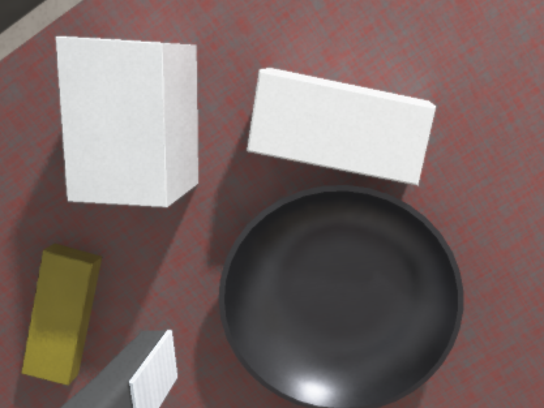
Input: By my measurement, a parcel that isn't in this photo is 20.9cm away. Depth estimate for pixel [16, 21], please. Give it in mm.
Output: Somewhere near 1282 mm.
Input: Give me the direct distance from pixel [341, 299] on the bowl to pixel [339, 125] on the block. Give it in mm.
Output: approx 105 mm
